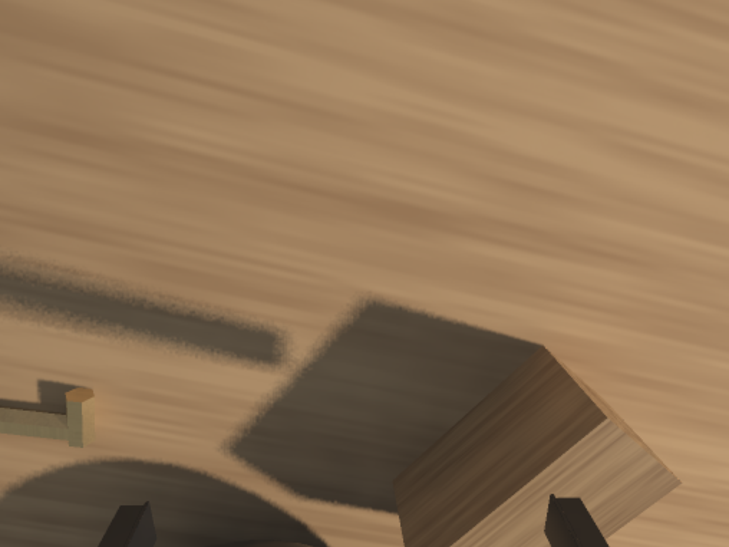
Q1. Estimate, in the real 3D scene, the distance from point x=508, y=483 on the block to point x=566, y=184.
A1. about 7 cm

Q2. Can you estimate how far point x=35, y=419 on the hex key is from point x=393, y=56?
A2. about 13 cm

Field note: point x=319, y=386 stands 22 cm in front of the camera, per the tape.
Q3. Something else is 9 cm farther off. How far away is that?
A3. 31 cm

